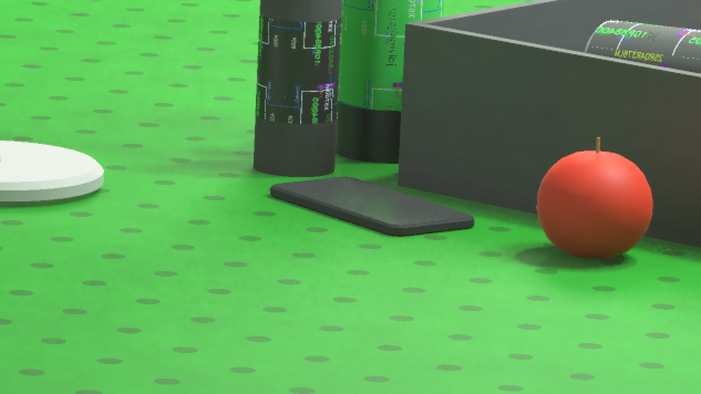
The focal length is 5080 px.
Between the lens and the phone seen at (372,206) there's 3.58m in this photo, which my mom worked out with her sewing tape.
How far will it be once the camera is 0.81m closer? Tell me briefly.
That would be 2.77m.

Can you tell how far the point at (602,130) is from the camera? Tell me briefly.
The depth is 3.57m.

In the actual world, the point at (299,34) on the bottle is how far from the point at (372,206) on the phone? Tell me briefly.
0.17m

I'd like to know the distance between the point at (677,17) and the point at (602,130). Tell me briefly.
0.37m

